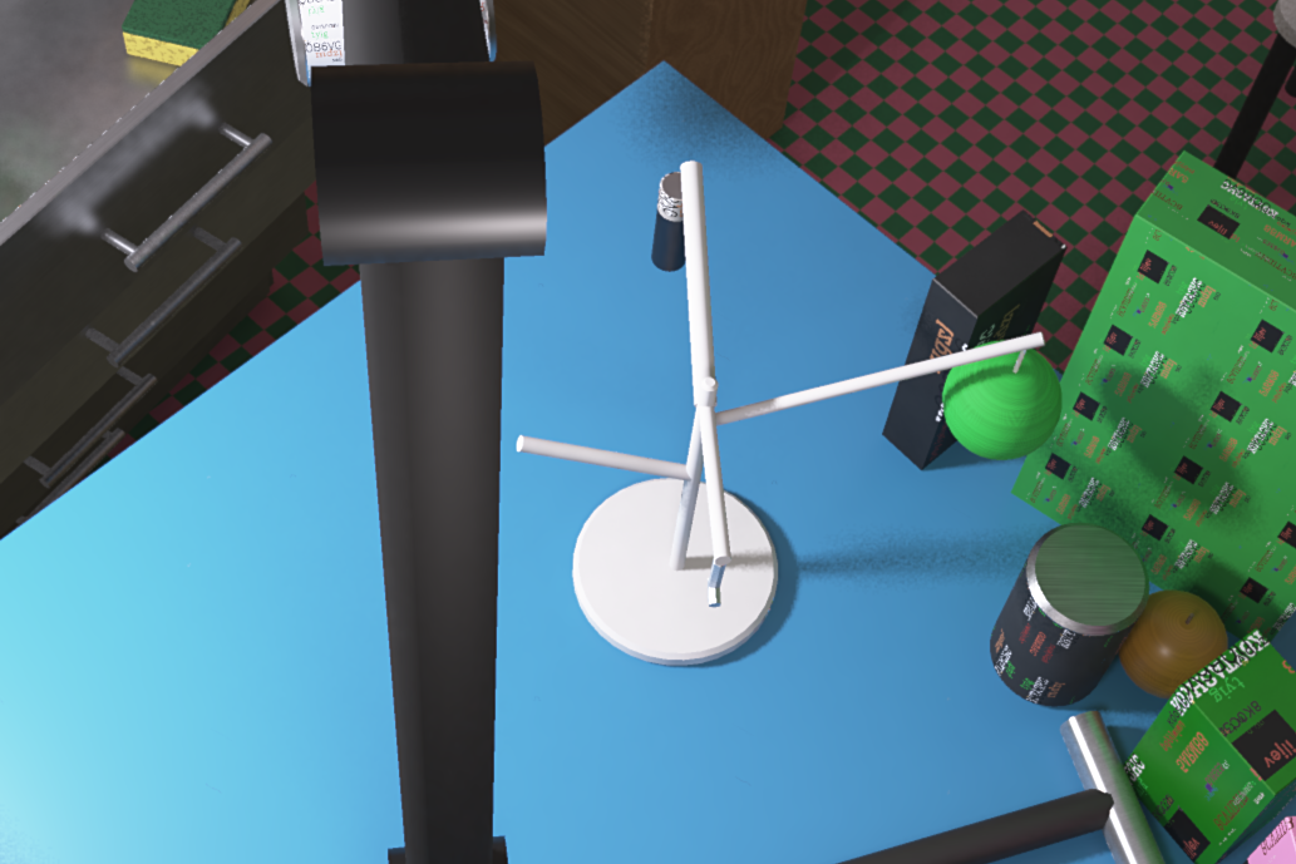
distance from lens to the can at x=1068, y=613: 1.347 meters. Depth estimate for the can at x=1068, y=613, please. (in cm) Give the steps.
Depth = 134.7 cm (your figure)
Answer: 134.7 cm
